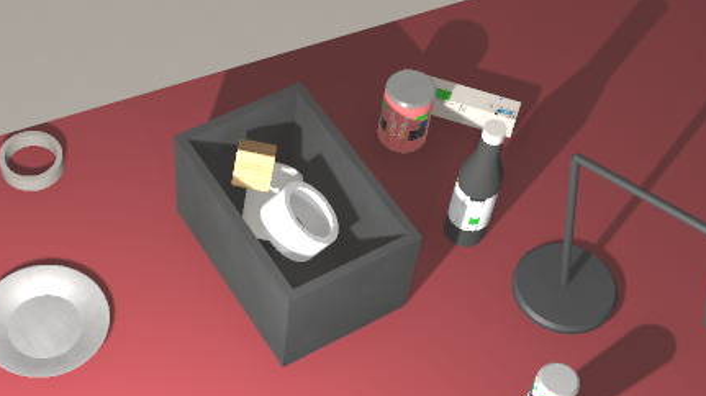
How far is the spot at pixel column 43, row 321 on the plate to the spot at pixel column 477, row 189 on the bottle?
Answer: 0.62 m
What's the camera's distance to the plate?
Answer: 1.67 m
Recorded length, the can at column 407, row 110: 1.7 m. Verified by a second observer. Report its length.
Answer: 1.7 m can't be right. It looks like about 0.12 m.
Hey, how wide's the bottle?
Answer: 0.06 m
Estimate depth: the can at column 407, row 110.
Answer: 1.77 m
